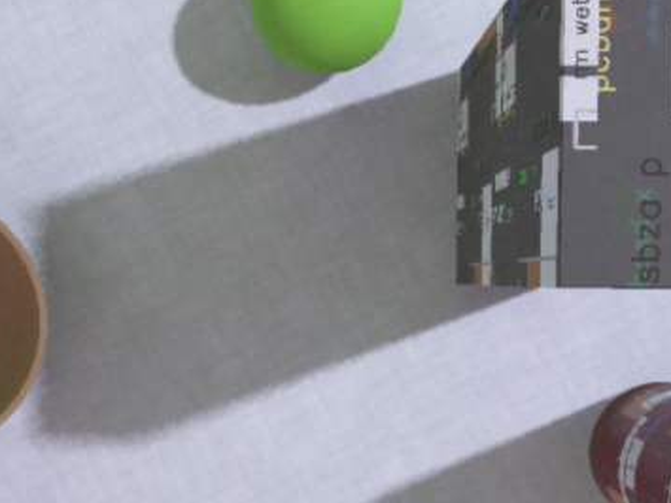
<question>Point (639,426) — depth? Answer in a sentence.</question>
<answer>The scene depth at point (639,426) is 42 cm.</answer>
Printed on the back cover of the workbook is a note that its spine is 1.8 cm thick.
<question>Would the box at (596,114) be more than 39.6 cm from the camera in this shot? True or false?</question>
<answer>false</answer>
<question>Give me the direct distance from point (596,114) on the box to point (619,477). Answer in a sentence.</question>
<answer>Taking depth into account, point (596,114) on the box and point (619,477) are 19.6 cm apart.</answer>
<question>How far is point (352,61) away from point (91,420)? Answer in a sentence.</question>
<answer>A straight line from point (352,61) to point (91,420) would be 18.5 cm long.</answer>
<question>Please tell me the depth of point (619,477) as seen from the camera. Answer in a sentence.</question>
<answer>The z-distance from the camera to point (619,477) is 42.5 cm.</answer>
